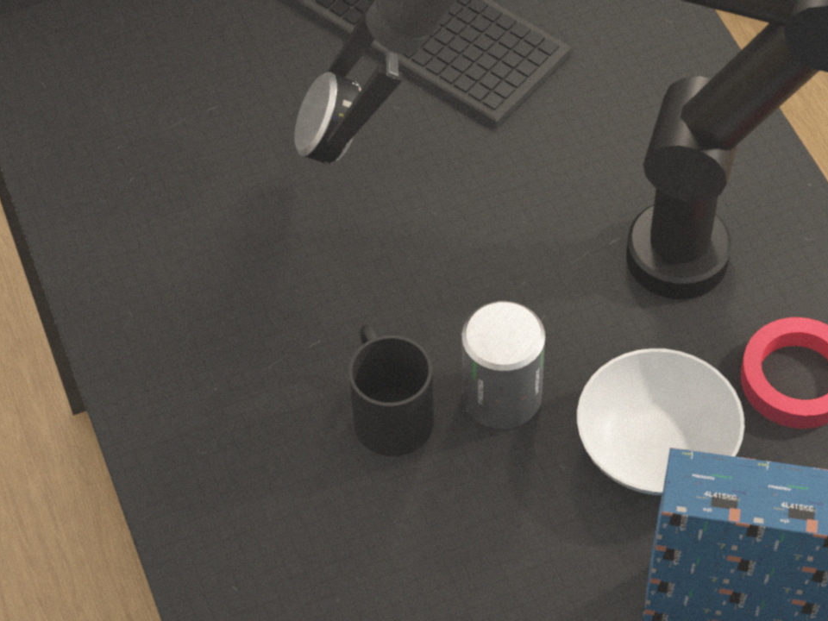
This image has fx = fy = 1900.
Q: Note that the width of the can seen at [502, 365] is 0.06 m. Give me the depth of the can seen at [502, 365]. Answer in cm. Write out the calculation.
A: True size ≈ 6.0 cm (given)
Edge pixels: (462, 365), (542, 365)
Size in pixels = 542 − 462 = 80 px
Distance from the camera = focal length × true size ÷ size in pixels = 1900 × 6.0 ÷ 80 = 142.5 cm
